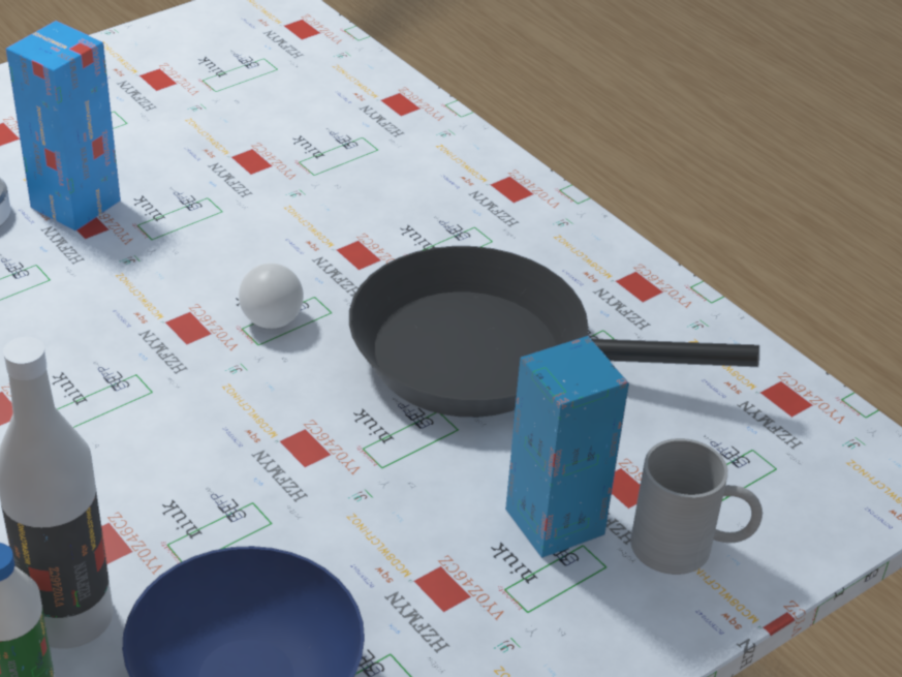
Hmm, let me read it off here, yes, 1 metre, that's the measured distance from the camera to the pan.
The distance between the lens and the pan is 1 metre.
